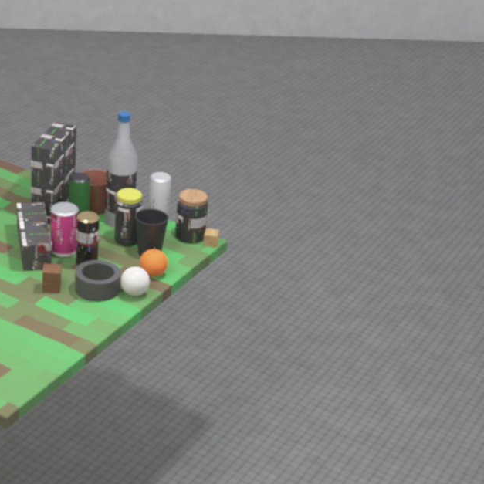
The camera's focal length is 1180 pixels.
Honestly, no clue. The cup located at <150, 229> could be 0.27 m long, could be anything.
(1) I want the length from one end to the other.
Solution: 0.11 m
